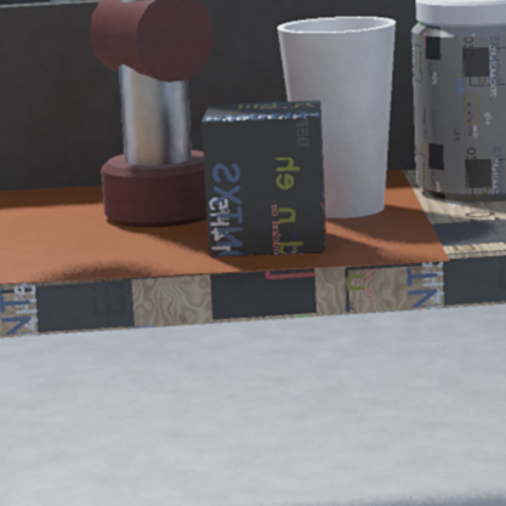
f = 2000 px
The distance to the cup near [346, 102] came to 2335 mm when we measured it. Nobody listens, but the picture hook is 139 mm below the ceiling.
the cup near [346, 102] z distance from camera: 2335 mm.
